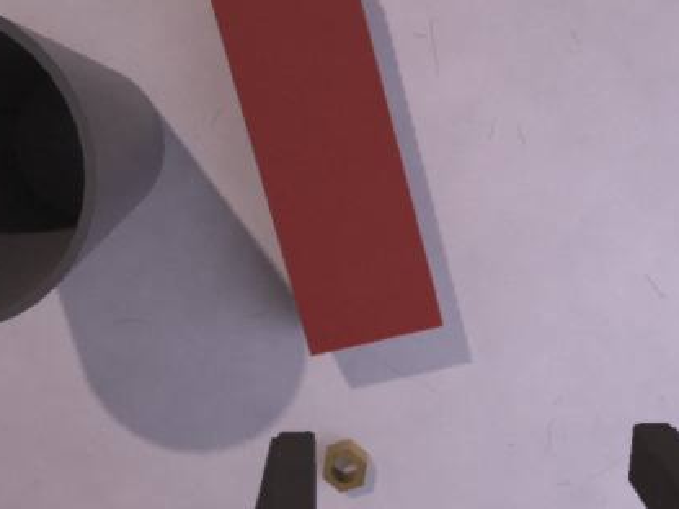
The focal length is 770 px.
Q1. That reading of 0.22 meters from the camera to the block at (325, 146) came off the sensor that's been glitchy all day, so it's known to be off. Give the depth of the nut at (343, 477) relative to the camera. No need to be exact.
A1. Roughly 0.3 meters.

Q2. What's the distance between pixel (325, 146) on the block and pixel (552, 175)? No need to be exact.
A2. Roughly 0.08 meters.

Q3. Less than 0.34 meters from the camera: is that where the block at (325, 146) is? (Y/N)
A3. Y.

